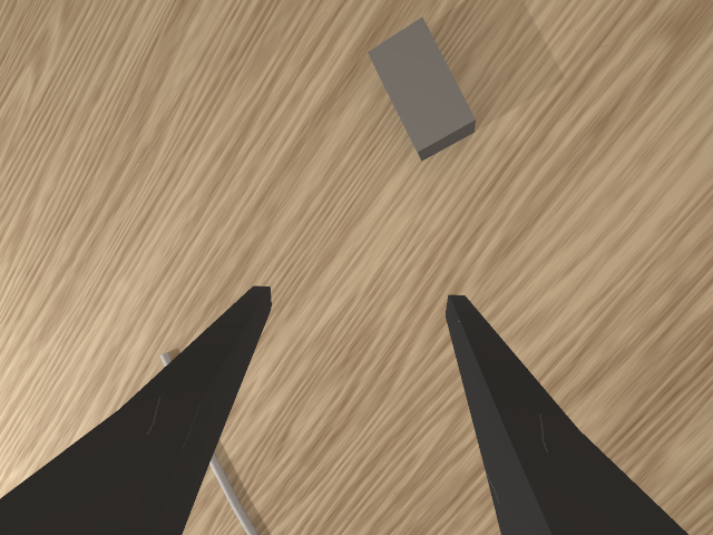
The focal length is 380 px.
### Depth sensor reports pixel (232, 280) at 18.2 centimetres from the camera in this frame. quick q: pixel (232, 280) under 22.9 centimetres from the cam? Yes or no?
Yes.

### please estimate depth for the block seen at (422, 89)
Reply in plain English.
14.1 centimetres.

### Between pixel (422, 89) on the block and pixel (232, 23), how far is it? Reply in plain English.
I get 10 centimetres.

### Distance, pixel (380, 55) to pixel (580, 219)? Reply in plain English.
Straight line: 9.7 centimetres.

